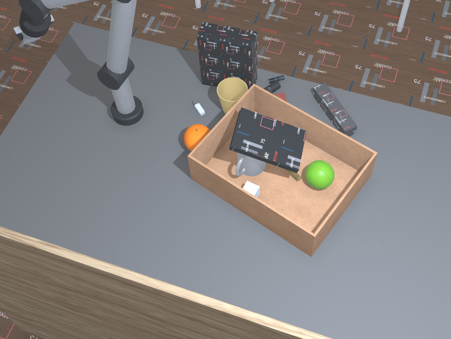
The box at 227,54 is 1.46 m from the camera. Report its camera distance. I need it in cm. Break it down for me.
Distance ≈ 146.0 cm (given)
Answer: 146.0 cm
